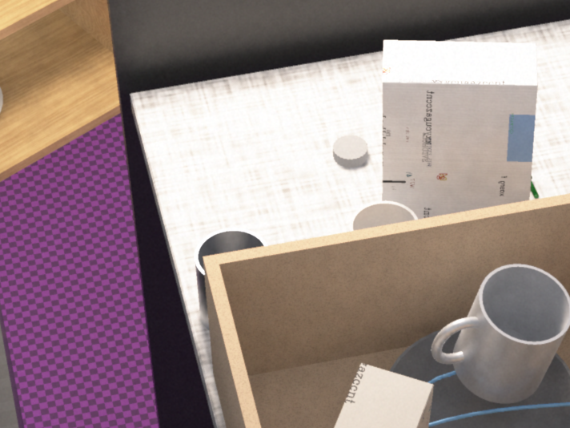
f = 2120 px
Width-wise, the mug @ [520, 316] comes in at 9cm.
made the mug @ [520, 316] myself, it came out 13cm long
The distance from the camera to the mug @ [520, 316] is 201cm.
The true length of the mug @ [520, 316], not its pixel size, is 13cm.
